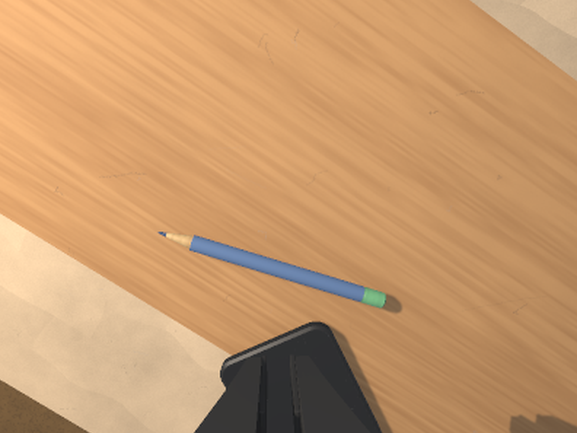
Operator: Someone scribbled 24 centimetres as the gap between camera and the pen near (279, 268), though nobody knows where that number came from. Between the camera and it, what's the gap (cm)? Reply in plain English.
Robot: Approximately 20 centimetres.
